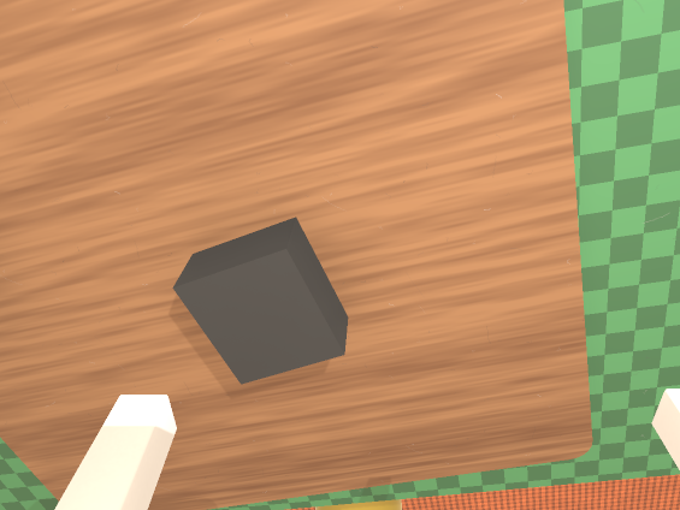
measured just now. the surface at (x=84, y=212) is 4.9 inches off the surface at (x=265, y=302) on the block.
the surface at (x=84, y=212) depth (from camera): 13.1 inches.
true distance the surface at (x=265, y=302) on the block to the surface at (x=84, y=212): 4.9 inches.
